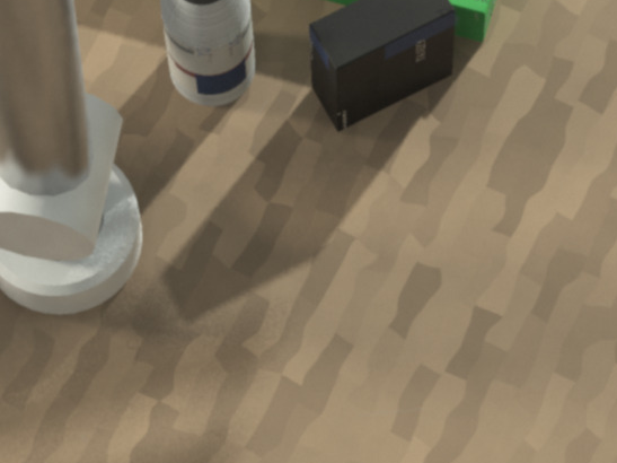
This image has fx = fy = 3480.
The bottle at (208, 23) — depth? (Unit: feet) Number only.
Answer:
5.5
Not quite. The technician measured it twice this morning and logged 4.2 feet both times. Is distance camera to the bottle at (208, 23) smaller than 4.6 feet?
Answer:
yes
